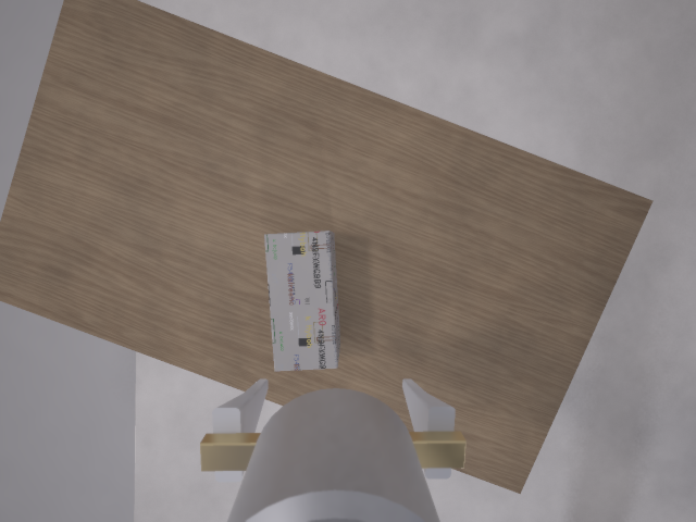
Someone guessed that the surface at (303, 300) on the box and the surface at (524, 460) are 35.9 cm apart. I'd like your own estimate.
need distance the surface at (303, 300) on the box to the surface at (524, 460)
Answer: ~28.6 cm
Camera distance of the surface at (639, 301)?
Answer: ~28.9 cm
